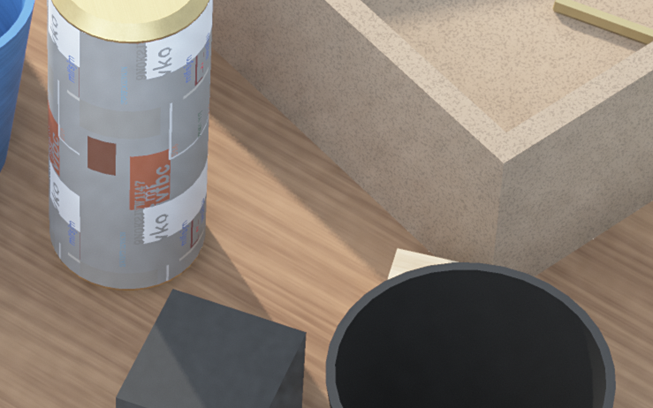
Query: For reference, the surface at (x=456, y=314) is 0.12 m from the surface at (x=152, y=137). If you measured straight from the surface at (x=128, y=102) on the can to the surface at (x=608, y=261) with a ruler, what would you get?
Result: Straight line: 0.2 m.
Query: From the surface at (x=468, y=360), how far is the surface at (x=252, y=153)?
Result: I get 0.16 m.
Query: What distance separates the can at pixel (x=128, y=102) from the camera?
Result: The depth is 1.52 m.
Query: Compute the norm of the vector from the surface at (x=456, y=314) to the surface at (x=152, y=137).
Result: It comes to 0.12 m.
